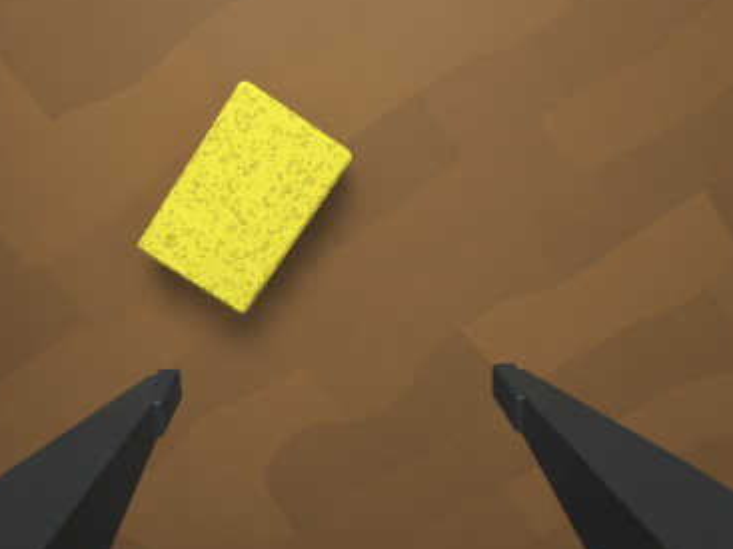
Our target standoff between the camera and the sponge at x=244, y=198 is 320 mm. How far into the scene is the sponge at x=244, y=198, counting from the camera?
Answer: 256 mm from the camera.
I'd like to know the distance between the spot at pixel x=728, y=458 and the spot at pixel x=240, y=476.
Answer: Around 279 mm, point to point.
